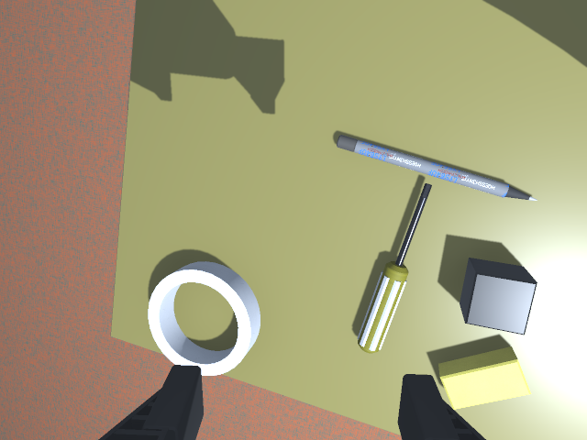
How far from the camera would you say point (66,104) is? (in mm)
1233 millimeters
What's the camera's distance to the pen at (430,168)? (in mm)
299 millimeters
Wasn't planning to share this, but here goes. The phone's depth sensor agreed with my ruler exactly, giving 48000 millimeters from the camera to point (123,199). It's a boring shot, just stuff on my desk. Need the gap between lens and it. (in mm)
About 386 millimeters, going by the photo. Is 48000 millimeters a typo?
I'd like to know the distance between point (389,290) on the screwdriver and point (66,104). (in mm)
1246 millimeters
